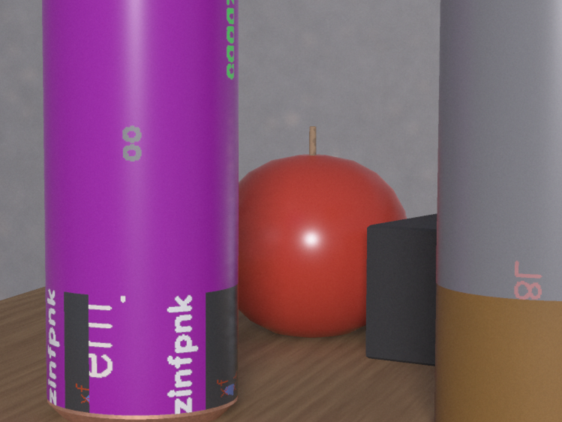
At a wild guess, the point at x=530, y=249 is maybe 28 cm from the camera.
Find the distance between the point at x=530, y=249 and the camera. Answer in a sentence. Seen from the camera, the point at x=530, y=249 lies at a depth of 36.5 cm.
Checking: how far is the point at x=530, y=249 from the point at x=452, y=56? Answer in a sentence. The straight-line distance between the point at x=530, y=249 and the point at x=452, y=56 is 5.2 cm.
